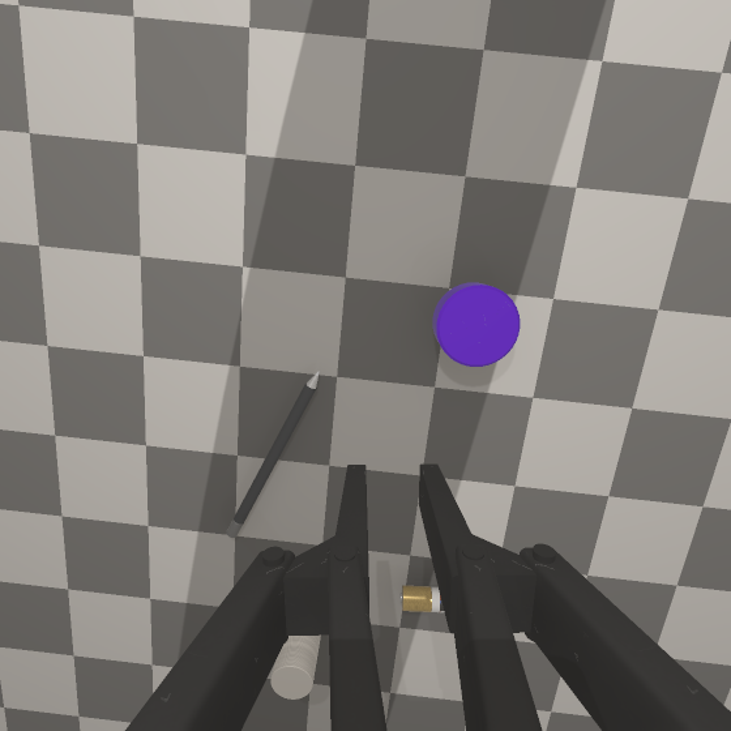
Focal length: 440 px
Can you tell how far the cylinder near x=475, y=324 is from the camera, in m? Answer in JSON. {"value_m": 0.219}
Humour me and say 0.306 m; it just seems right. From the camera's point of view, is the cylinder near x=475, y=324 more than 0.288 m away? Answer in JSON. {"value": false}
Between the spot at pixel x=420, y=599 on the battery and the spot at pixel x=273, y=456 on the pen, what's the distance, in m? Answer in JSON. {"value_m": 0.127}
